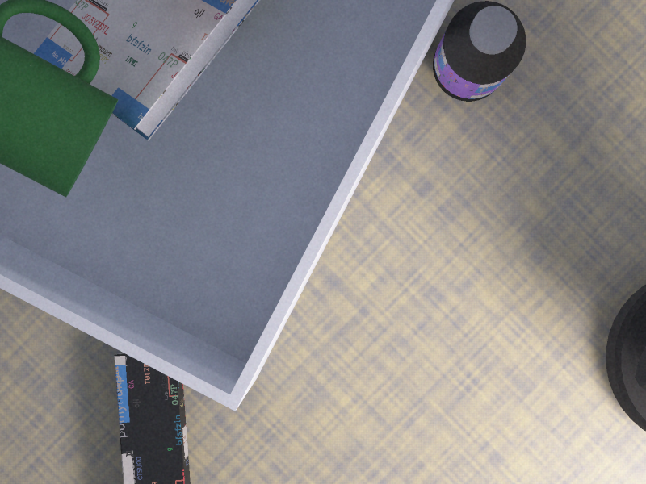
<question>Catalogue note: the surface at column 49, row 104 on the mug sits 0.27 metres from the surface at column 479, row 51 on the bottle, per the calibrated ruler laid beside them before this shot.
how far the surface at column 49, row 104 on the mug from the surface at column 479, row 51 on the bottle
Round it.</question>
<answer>0.27 metres</answer>
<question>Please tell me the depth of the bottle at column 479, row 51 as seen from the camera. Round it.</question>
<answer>0.75 metres</answer>
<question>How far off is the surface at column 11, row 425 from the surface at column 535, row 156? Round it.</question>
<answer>0.43 metres</answer>
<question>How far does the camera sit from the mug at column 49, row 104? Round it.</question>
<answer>0.67 metres</answer>
